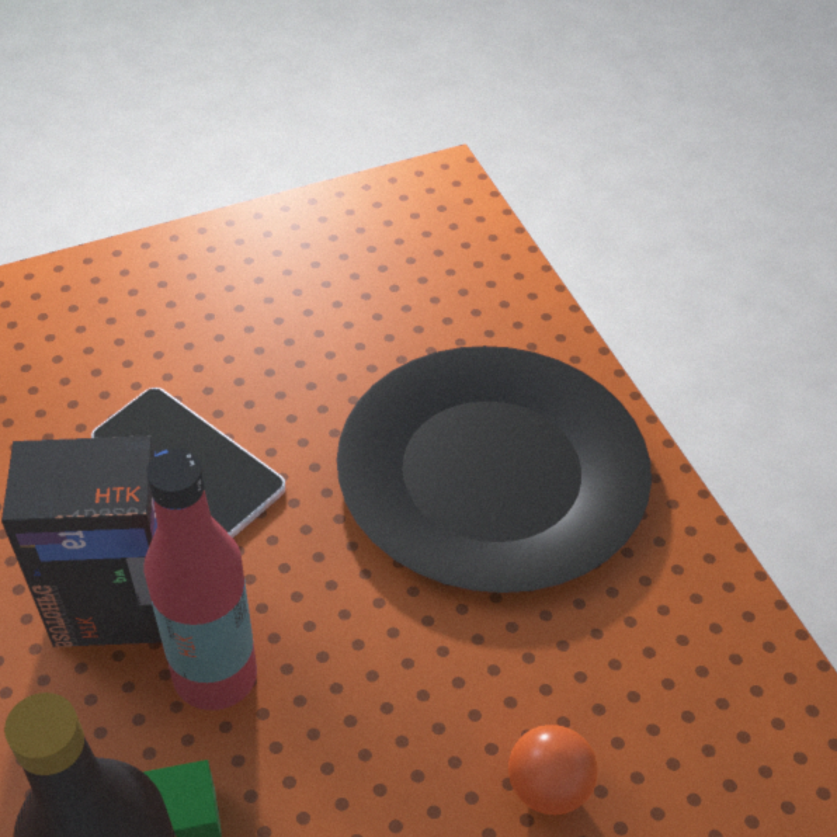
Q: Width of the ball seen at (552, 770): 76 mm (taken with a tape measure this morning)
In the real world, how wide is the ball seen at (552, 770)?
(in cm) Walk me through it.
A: Real size = 7.6 cm (from the question)
So the width is 7.6 cm.
